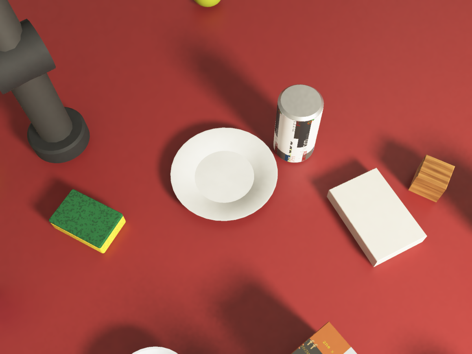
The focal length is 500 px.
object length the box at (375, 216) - 13 centimeters
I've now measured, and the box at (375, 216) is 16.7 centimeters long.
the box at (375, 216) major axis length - 16.7 centimeters
